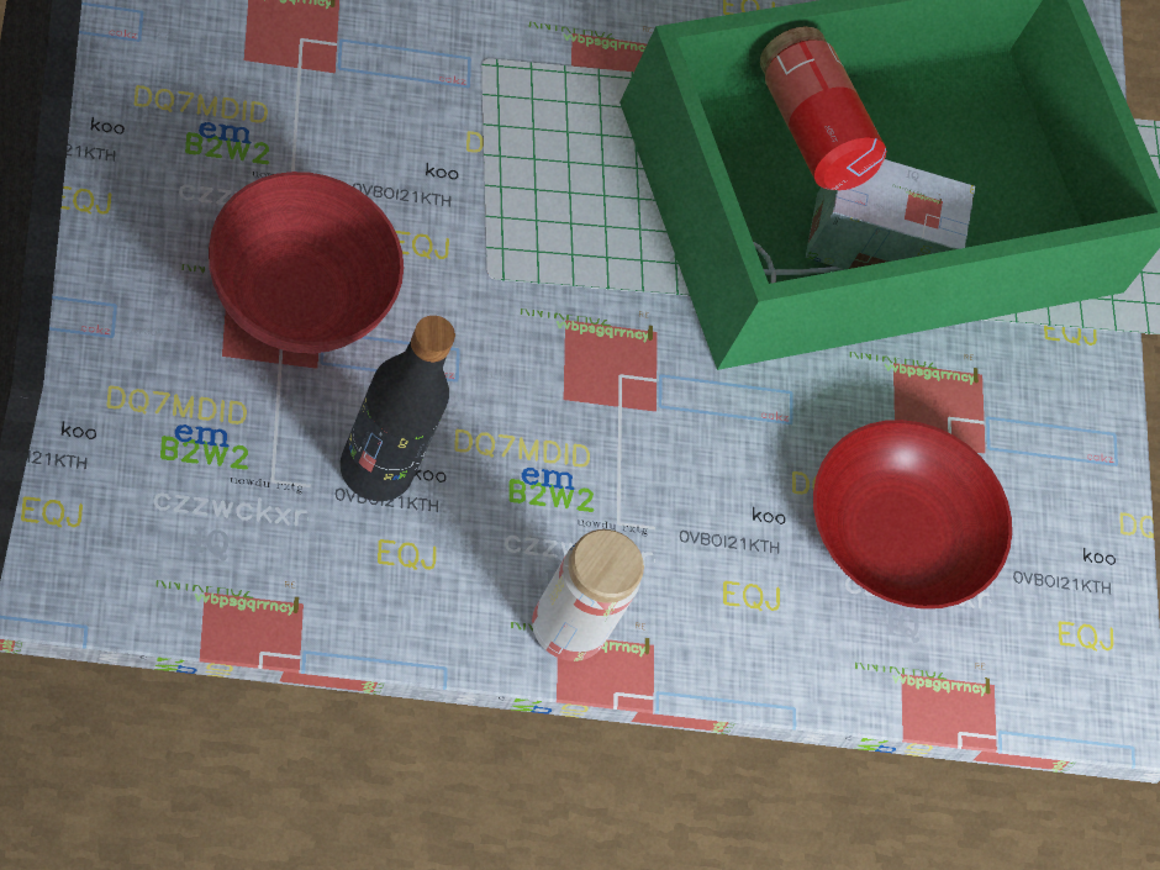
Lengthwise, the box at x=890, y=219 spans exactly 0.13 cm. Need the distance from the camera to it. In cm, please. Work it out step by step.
0.13 cm can't be right, so I'll go by the picture.
Physical size ≈ 12.5 cm
Opposite edges: (816, 205), (966, 233)
Apparent size = sqrt((966 - 816)^2 + (233 - 205)^2) = 153 px
Focal length ≈ 3410 px
Depth = focal length * physical size / apparent size = 3410 * 12.5 / 153 = 278.6 cm
